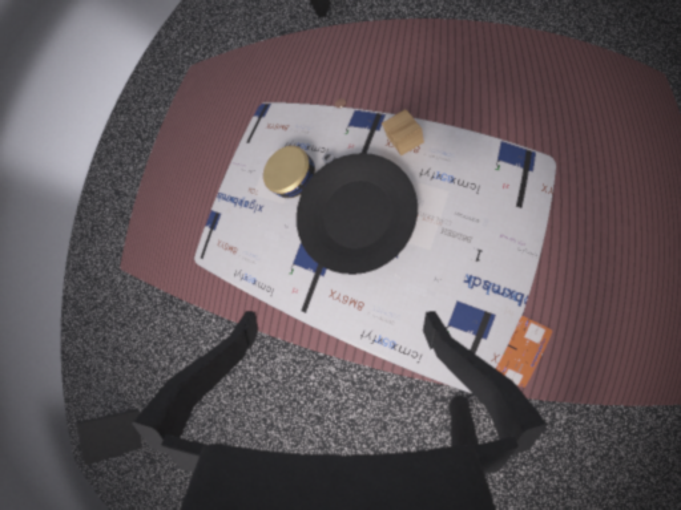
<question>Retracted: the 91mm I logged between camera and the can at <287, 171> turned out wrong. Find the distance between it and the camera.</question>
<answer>428mm</answer>
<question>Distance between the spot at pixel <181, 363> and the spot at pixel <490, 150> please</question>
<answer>2013mm</answer>
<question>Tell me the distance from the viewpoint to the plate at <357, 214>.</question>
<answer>412mm</answer>
